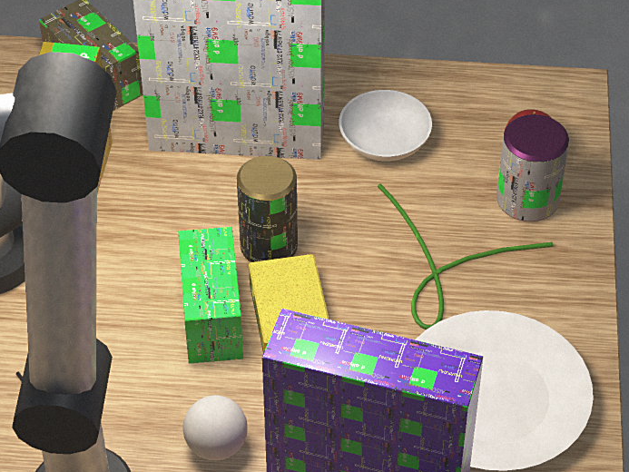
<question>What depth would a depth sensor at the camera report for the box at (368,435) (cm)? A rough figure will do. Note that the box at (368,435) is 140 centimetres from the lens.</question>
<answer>140</answer>
